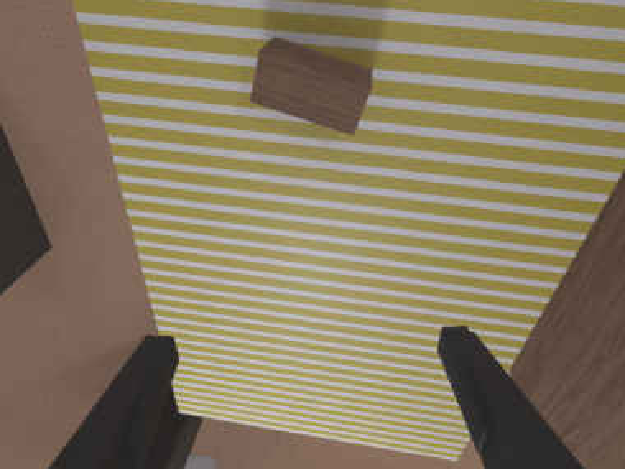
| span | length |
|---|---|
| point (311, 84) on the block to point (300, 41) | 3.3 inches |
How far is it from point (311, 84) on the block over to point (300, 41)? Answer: 3.3 inches
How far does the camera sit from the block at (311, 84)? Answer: about 16.1 inches
